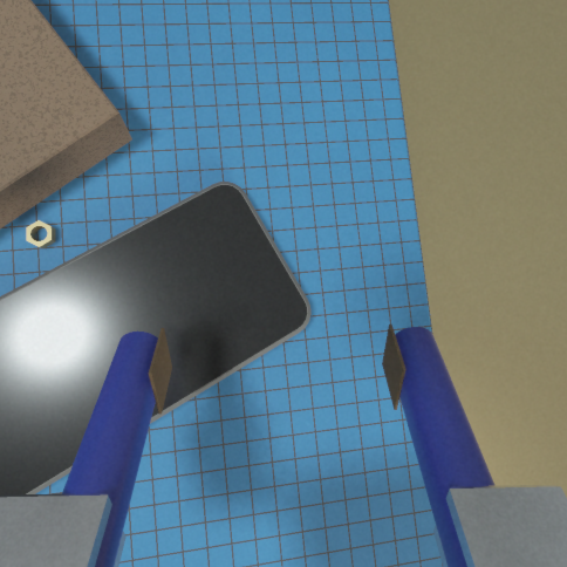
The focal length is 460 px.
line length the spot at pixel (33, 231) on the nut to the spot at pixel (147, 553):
13.8 centimetres
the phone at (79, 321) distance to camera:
18.2 centimetres
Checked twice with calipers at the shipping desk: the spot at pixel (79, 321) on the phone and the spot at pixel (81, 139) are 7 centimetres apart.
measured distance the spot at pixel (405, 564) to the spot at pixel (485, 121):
125 centimetres
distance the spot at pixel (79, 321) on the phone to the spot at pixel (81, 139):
7 centimetres
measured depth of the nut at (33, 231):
18.6 centimetres
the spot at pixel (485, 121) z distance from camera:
121 centimetres
